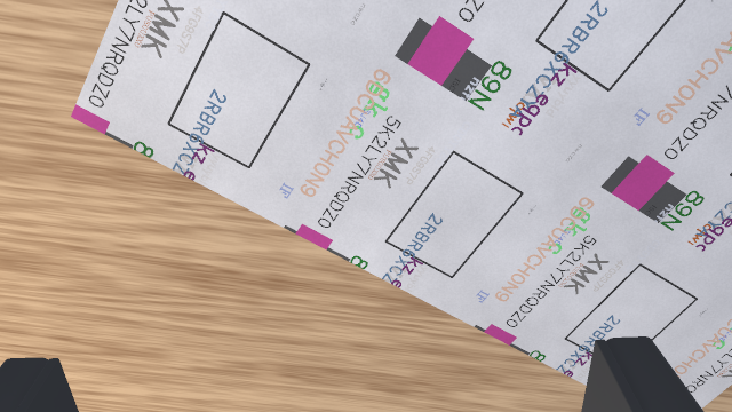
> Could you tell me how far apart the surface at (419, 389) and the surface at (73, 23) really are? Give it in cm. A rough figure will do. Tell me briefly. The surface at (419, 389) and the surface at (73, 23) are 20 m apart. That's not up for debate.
I think there's been a mix-up: it looks like 20 cm, not 20 m.
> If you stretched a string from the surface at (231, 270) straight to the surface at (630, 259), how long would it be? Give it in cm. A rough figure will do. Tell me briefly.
~16 cm
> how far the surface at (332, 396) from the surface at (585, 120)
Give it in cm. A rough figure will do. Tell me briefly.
Approximately 16 cm.
